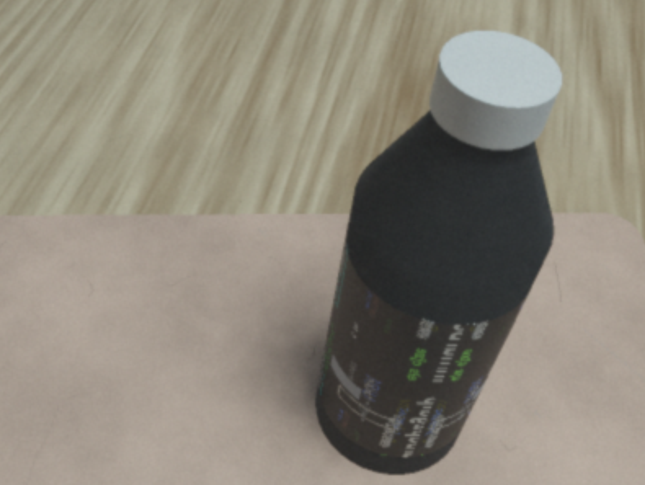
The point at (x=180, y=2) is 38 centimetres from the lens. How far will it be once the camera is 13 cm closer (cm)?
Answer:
25 cm
